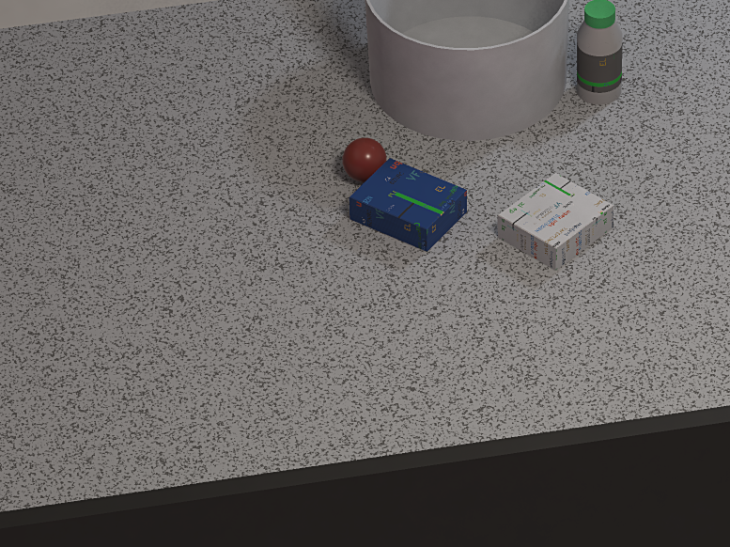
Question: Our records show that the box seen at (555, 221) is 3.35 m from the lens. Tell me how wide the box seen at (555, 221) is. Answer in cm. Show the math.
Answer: Depth = 335.0 cm (from the question)
Opposite edges: (518, 248), (591, 194)
Apparent size = sqrt((591 - 518)**2 + (248 - 194)**2) = 91 px
Focal length ~ 4920 px
True size = depth * apparent size / focal length = 335.0 * 91 / 4920 = 6.2 cm
